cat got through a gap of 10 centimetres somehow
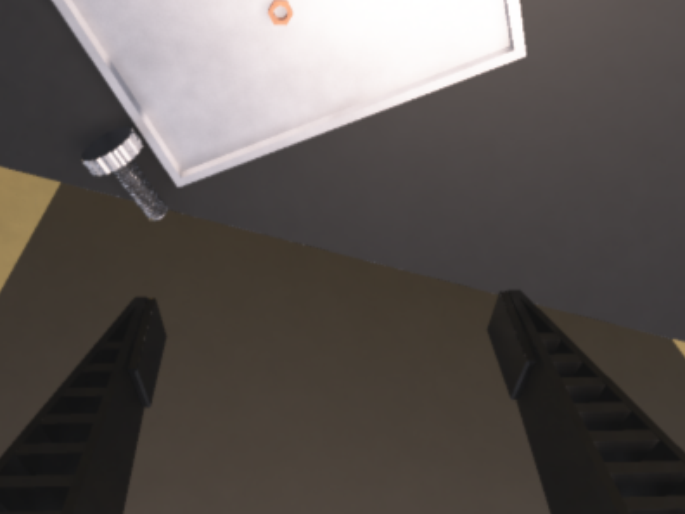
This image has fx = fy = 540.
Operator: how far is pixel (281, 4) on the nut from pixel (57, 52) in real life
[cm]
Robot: About 14 centimetres.
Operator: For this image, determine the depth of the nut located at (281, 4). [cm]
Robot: Looks like 30.2 centimetres.
